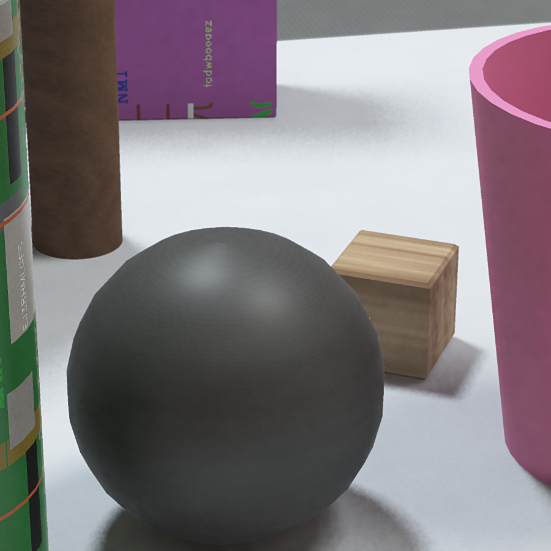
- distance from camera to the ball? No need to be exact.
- ~37 cm
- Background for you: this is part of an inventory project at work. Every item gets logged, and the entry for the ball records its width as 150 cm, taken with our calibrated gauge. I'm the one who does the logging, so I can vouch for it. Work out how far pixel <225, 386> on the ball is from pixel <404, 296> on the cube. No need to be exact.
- ~11 cm
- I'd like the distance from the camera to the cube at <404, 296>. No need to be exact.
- ~47 cm
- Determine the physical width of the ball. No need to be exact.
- About 6 cm, going by the photo. Is 150 cm a typo?
